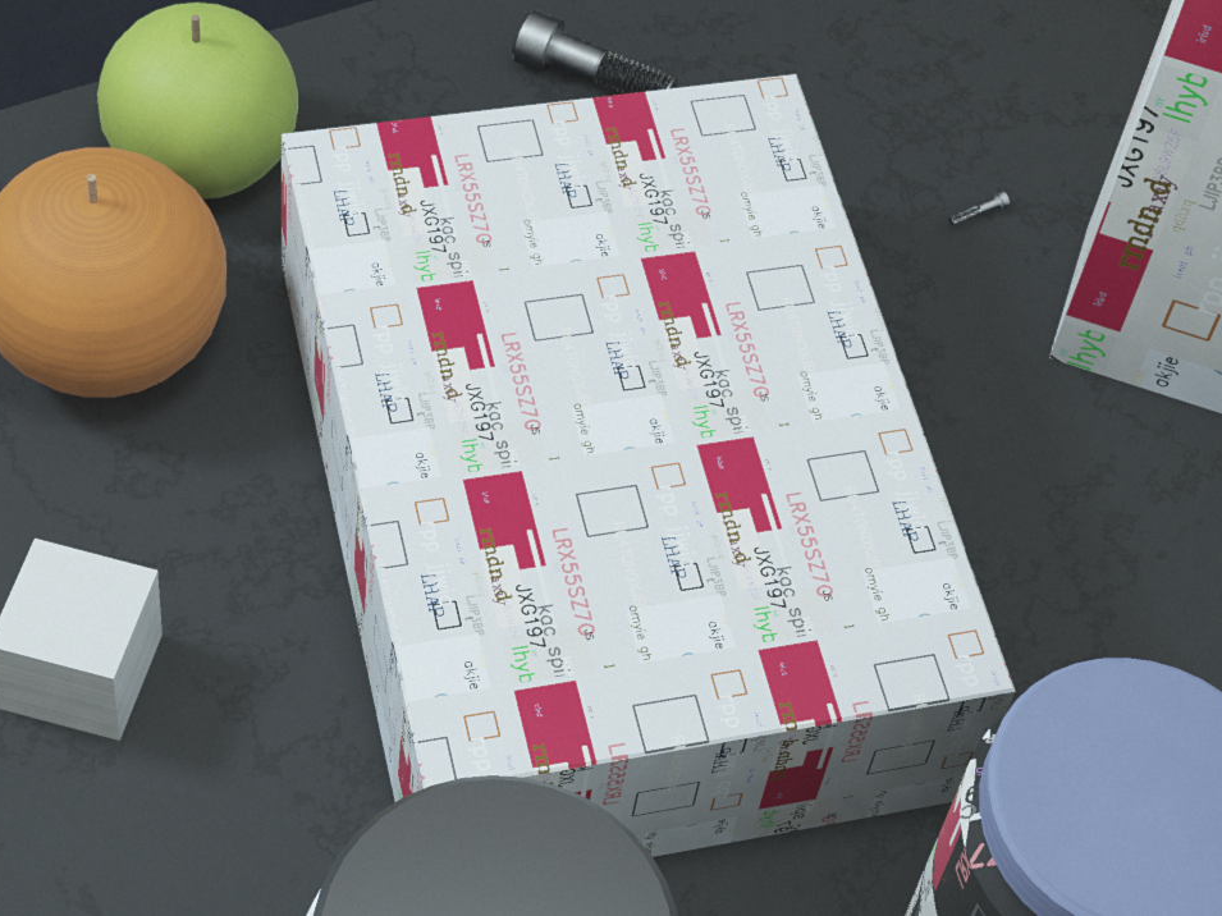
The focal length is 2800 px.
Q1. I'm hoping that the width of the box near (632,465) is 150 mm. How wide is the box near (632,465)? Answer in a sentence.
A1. The width of the box near (632,465) is 165 mm.

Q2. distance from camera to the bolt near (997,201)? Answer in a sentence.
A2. Along the camera's viewing axis, the bolt near (997,201) is 915 mm out.

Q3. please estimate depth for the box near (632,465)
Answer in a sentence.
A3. The depth of the box near (632,465) is 766 mm.

